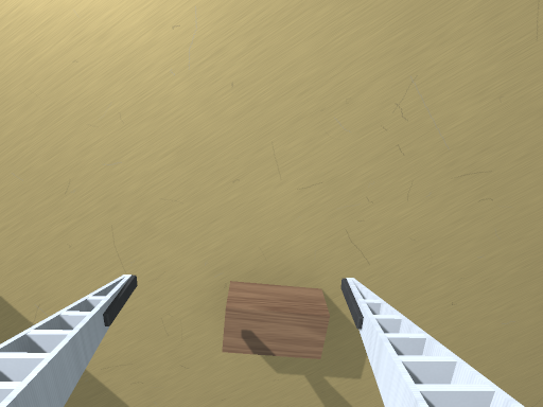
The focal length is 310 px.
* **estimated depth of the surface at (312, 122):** 192 mm
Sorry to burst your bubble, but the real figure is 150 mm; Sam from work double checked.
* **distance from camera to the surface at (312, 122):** 150 mm
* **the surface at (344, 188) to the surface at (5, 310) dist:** 205 mm
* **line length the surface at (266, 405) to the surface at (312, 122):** 187 mm
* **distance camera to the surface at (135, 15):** 133 mm
